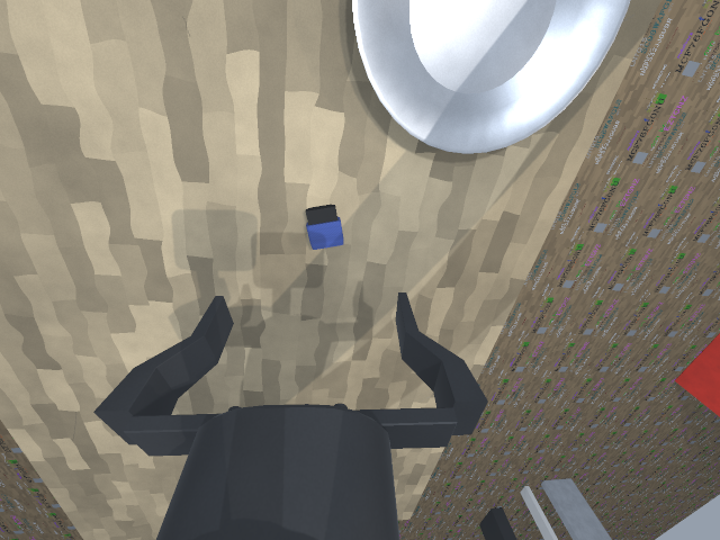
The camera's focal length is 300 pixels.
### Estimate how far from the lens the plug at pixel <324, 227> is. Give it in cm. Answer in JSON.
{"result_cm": 23.3}

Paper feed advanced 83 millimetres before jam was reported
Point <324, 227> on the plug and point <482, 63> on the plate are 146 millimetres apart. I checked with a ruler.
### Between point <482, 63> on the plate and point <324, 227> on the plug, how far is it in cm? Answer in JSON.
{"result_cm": 14.6}

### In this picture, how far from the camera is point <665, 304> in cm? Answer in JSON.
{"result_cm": 152}

